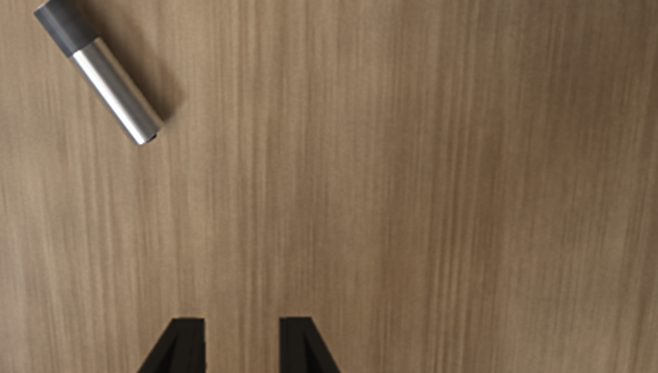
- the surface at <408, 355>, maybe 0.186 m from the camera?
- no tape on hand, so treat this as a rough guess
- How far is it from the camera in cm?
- ~23.1 cm
